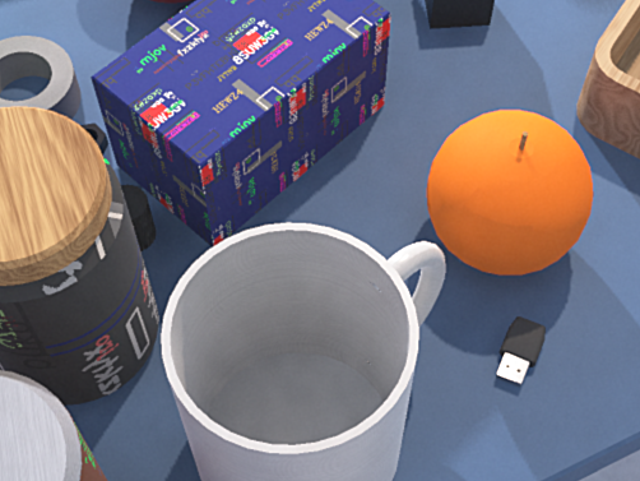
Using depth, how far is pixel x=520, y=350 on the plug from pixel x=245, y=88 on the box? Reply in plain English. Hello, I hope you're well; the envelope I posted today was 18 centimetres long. My estimate is 17.1 centimetres.
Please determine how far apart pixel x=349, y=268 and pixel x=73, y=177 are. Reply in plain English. Somewhere around 10.6 centimetres.
